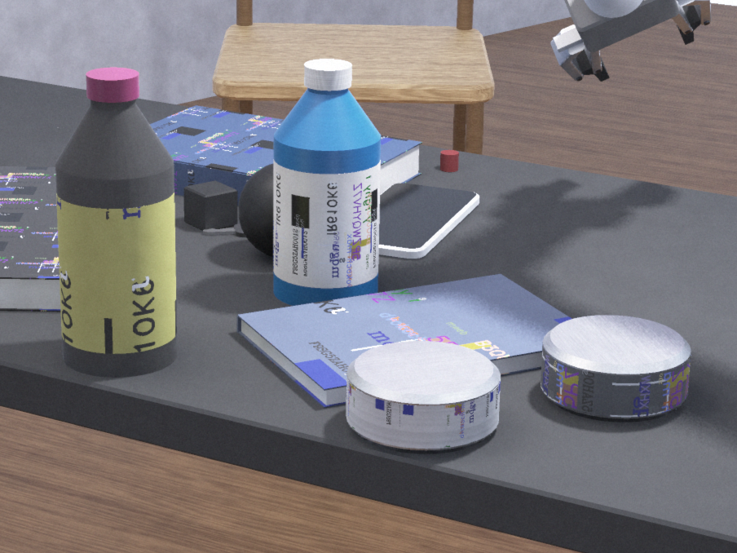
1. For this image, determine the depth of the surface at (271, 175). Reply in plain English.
Close to 1.336 meters.
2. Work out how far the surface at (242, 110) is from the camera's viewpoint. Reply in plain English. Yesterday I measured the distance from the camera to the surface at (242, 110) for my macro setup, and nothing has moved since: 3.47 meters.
Depth: 3.47 meters.
